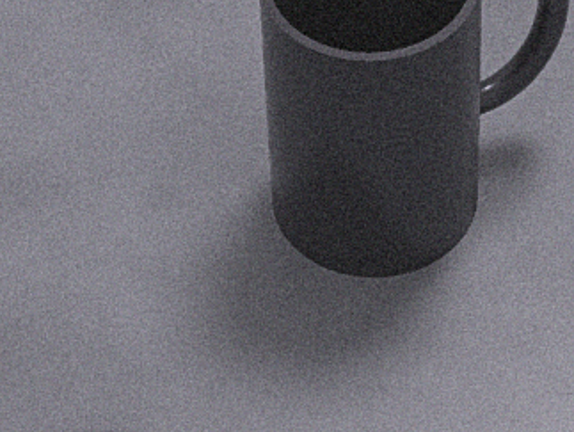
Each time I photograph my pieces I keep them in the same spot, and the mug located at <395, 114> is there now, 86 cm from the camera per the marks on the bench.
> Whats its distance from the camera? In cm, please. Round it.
86
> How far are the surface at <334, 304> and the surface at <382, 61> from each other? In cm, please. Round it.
10
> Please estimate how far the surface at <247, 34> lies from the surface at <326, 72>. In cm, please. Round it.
13
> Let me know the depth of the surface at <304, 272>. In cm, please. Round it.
92
